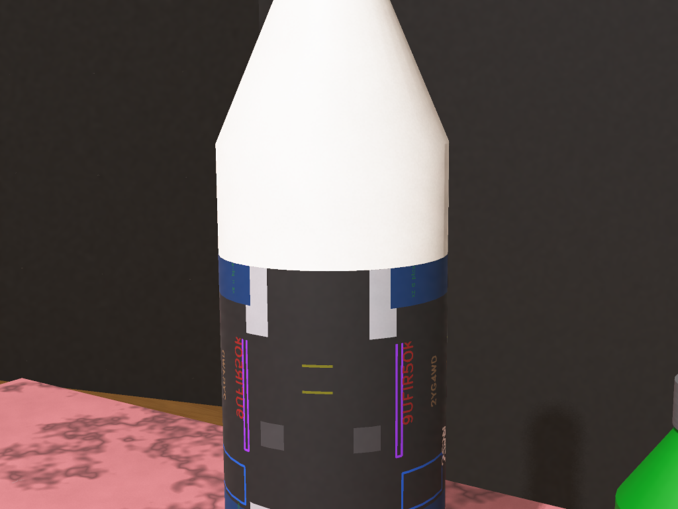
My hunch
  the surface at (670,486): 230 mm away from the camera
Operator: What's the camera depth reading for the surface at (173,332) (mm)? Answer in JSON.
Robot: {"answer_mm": 3156}
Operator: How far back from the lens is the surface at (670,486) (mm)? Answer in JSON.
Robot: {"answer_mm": 266}
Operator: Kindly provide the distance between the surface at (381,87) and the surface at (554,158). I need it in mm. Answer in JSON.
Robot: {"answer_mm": 507}
